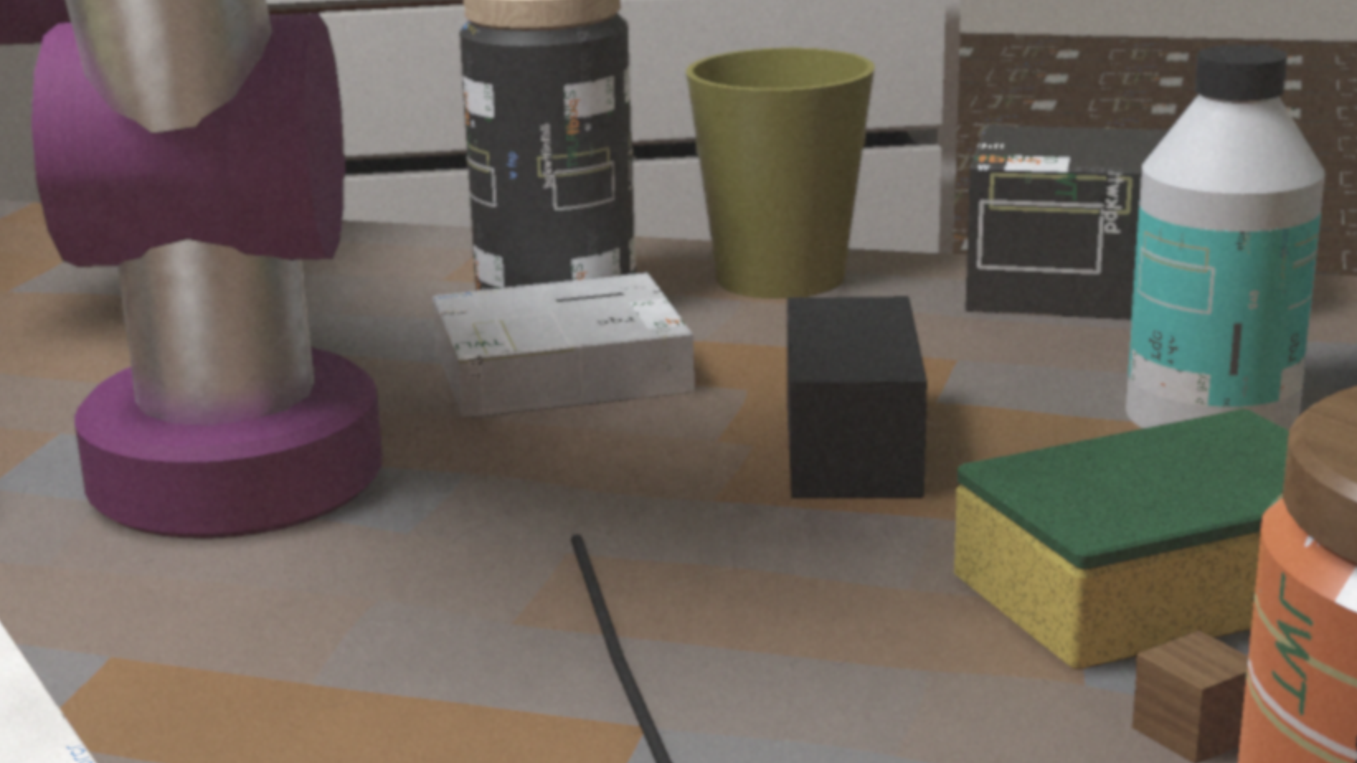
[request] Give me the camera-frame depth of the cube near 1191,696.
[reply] approx. 22 inches
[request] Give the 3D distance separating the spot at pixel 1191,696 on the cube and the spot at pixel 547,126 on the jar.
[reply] approx. 16 inches
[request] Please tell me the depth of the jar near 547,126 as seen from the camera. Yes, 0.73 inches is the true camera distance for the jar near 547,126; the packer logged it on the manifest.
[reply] It looks closer to 33 inches, so I'd double-check that 0.73 inches.
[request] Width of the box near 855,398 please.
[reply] approx. 2 inches
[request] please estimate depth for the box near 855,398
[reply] approx. 28 inches
